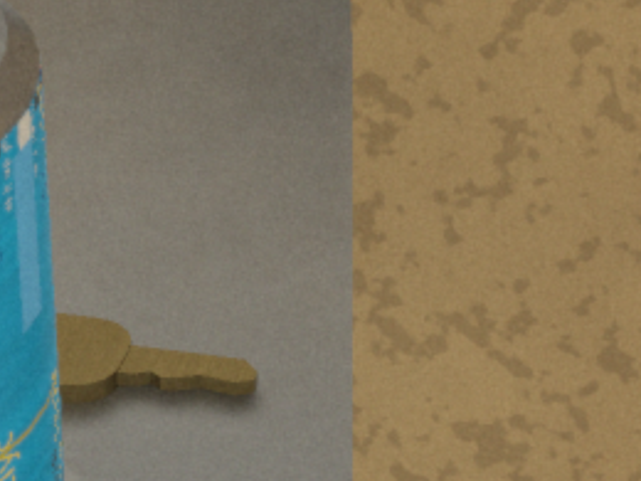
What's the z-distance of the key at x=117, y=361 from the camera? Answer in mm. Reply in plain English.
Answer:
The depth is 565 mm.
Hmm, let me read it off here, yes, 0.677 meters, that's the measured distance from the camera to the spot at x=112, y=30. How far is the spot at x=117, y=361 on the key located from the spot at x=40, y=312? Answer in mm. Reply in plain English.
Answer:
120 mm
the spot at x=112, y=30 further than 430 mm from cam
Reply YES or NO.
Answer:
YES
